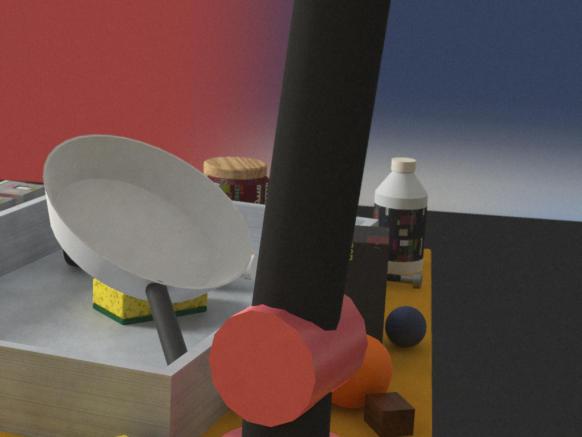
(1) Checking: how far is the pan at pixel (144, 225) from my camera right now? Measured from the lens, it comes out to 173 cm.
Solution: Based on your figure, 173 cm.
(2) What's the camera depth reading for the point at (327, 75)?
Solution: 107.5 cm.
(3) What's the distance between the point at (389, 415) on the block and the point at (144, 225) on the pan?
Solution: 51.9 cm
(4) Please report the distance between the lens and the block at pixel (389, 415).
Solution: The camera is 134.8 cm from the block at pixel (389, 415).
